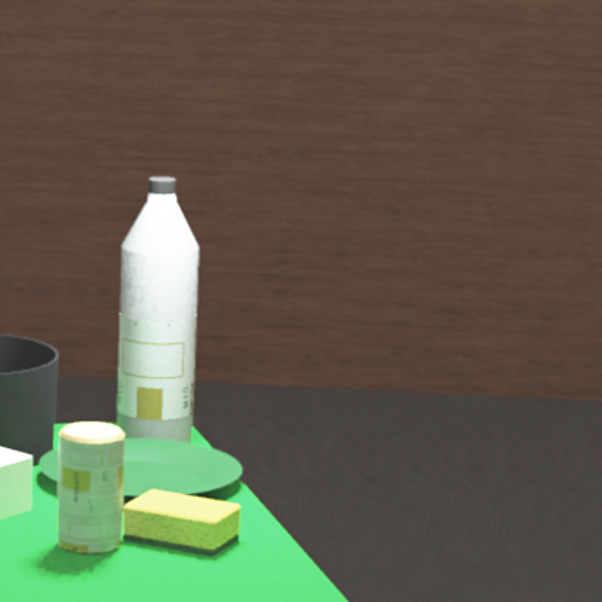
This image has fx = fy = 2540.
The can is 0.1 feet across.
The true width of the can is 0.1 feet.
